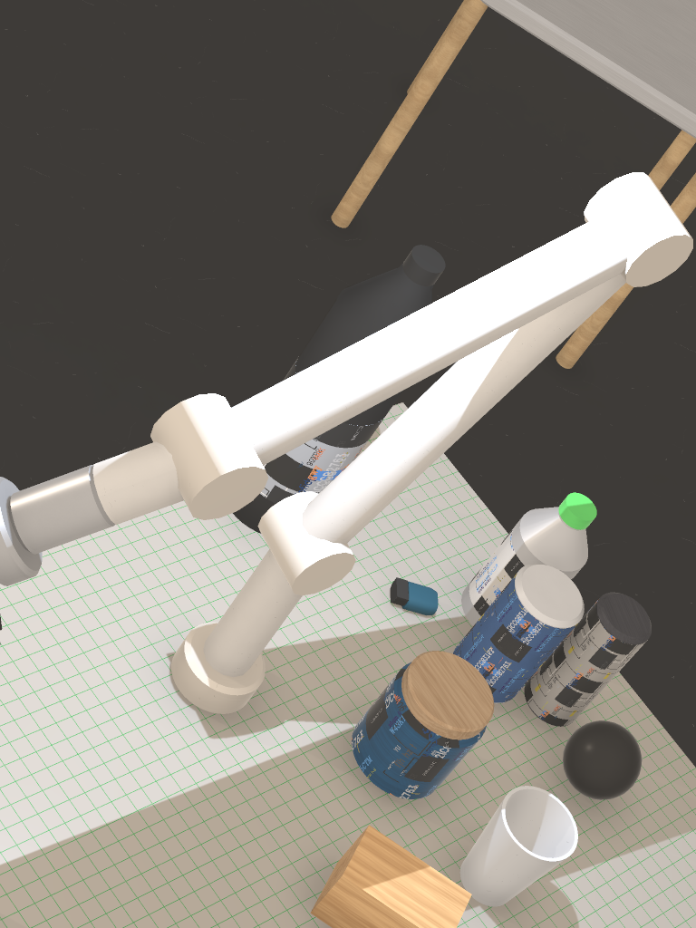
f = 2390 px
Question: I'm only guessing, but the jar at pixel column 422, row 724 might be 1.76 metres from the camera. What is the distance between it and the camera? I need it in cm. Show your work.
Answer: Physical span: about 8.2 cm
Edges: (384, 690), (462, 758)
Span in pixels = sqrt((462 - 384)^2 + (758 - 690)^2) = 103 px
Depth = focal length * physical span / span in pixels = 2390 * 8.2 / 103 = 190.3 cm
